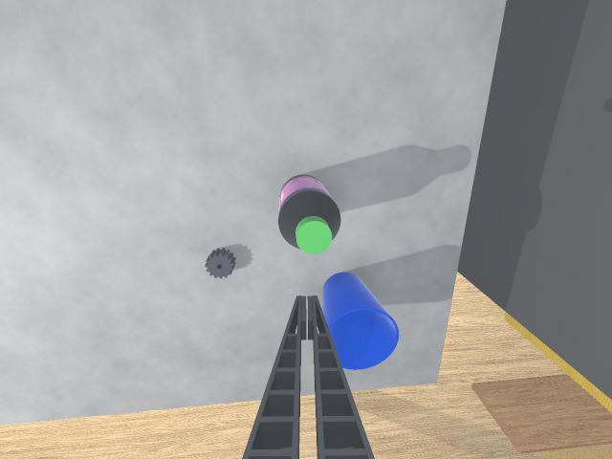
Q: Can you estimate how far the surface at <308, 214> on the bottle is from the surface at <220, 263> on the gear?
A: As the crow flies, the surface at <220, 263> on the gear to the surface at <308, 214> on the bottle is 17.4 cm.
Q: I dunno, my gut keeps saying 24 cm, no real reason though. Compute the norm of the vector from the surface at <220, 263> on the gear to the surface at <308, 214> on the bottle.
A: Measured in 3D, the distance from the surface at <220, 263> on the gear to the surface at <308, 214> on the bottle is 17.4 cm.
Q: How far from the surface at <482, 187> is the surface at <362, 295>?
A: From the surface at <362, 295> to the surface at <482, 187> it is 61.5 cm.
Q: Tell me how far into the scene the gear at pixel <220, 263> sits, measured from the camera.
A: The range from the camera to the gear at pixel <220, 263> is 35.5 cm.
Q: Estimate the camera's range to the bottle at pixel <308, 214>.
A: The camera sees the bottle at pixel <308, 214> at a depth of 23.7 cm.
